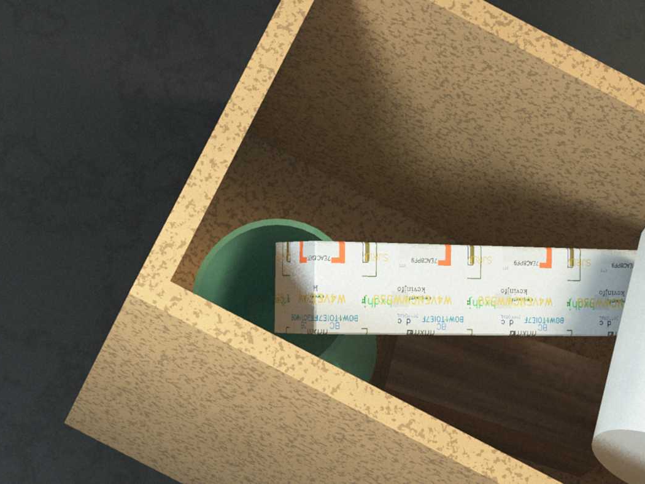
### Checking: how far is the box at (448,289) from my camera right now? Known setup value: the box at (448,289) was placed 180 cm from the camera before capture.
180 cm.

